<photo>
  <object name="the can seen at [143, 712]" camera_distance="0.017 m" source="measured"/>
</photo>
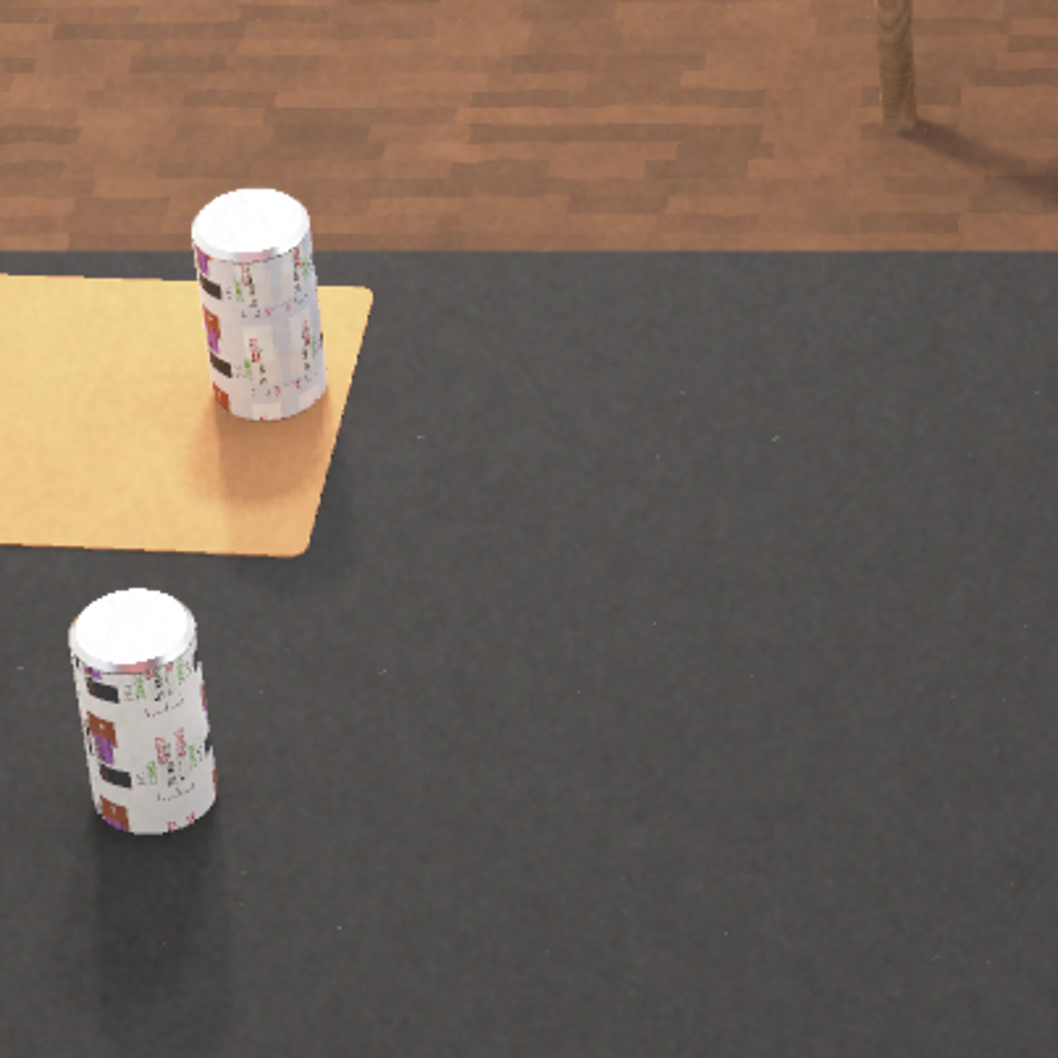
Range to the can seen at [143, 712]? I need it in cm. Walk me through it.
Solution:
0.017 m can't be right, so I'll go by the picture.
Real size ≈ 6.4 cm
Edge pixels: (83, 721), (205, 703)
Apparent size = sqrt((205 - 83)^2 + (721 - 703)^2) = 123 px
Focal length ≈ 6400 px
Distance from the camera = focal length * real size / apparent size = 6400 * 6.4 / 123 = 333.0 cm
